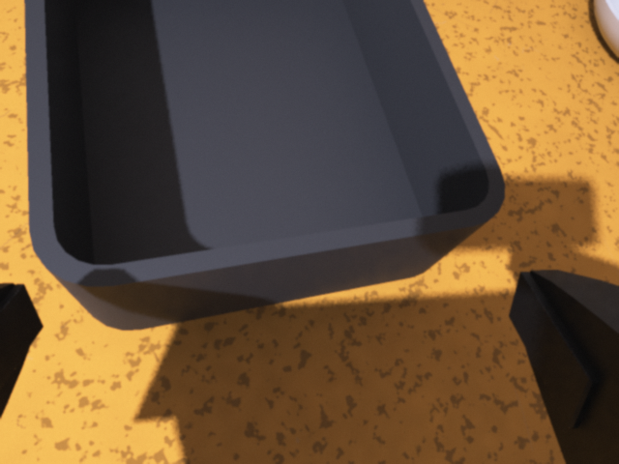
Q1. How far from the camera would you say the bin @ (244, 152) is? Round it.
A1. About 21 centimetres.

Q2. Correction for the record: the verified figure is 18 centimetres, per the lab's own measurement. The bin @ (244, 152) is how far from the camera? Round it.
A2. 18 centimetres.

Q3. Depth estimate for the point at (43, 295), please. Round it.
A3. About 15 centimetres.

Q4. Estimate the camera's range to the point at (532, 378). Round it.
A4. About 17 centimetres.

